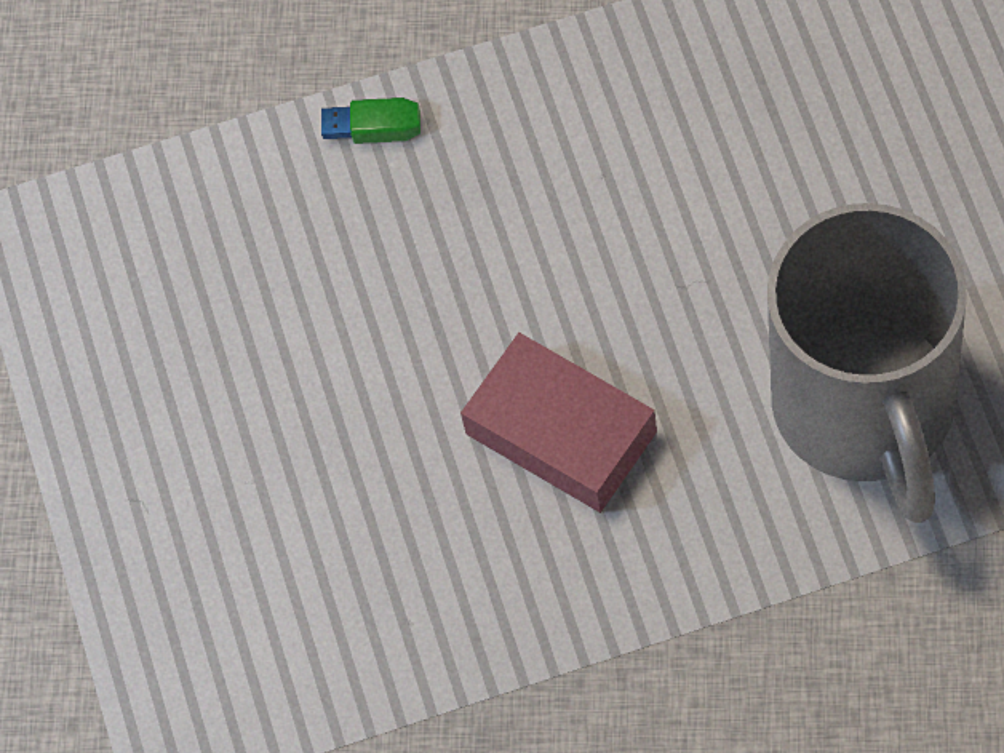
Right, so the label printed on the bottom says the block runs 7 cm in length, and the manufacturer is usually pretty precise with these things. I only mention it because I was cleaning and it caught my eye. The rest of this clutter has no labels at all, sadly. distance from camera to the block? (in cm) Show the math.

True size = 7.0 cm (your figure)
Opposite edges: (486, 378), (633, 465)
Size in pixels = √((633 - 486)² + (465 - 378)²) = 171 px
Focal length ≈ 3120 px
Depth = focal length × true size / size in pixels = 3120 × 7.0 / 171 = 127.7 cm
